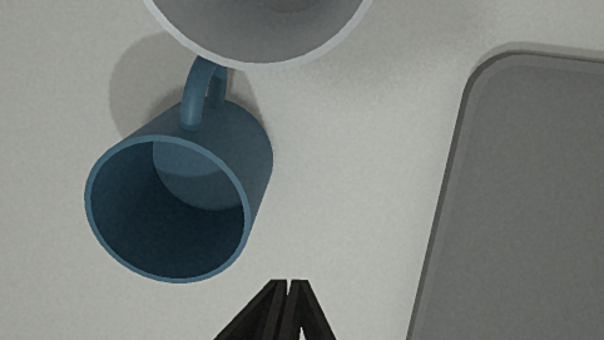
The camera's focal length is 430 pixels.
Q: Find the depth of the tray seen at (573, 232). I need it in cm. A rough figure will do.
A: 28 centimeters
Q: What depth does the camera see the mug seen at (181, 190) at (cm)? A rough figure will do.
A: 29 centimeters
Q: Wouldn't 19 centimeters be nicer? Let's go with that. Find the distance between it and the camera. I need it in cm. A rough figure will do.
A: 29 centimeters
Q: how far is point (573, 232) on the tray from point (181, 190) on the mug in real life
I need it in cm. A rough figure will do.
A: 26 centimeters
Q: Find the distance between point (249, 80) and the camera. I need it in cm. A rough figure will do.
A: 27 centimeters
